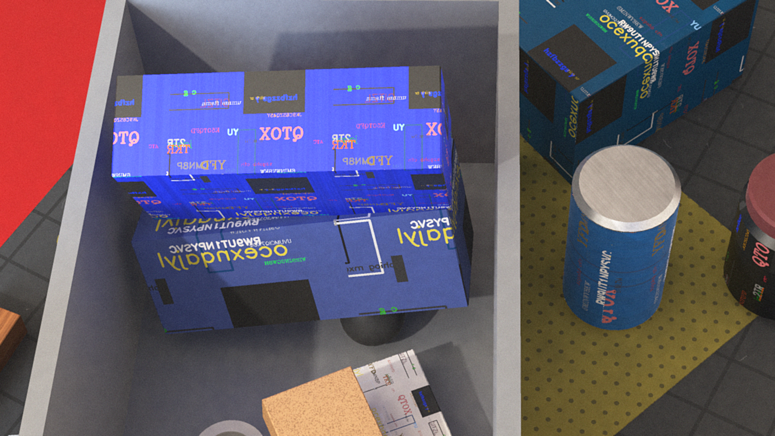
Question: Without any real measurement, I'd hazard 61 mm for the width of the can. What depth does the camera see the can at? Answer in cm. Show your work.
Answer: True span: about 6.5 cm
Endpoints: (567, 229), (671, 246)
Apparent span = sqrt((671 - 567)^2 + (246 - 229)^2) = 105 px
Focal length: about 1570 px
Distance = focal length * true span / apparent span = 1570 * 6.5 / 105 = 97.2 cm
